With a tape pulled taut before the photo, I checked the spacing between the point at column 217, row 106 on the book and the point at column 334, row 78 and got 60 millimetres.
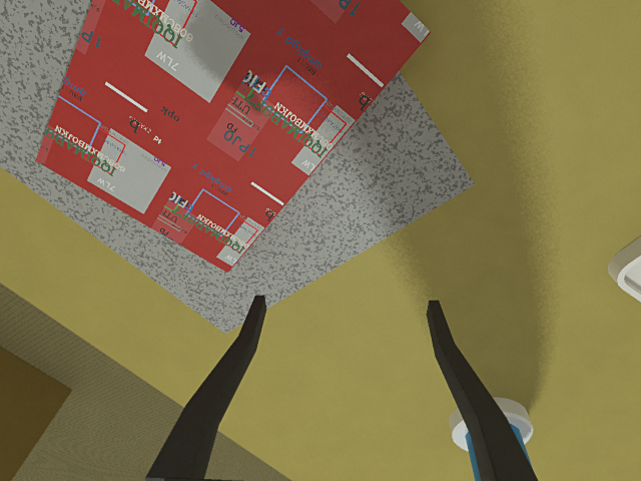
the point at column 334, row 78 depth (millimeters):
185
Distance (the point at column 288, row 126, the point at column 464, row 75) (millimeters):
91
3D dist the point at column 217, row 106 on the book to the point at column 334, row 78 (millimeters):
60
